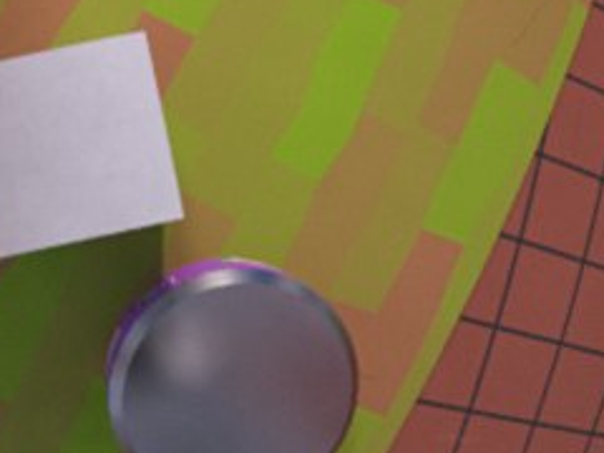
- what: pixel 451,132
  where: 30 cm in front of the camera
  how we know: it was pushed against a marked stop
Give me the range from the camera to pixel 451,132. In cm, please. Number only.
30
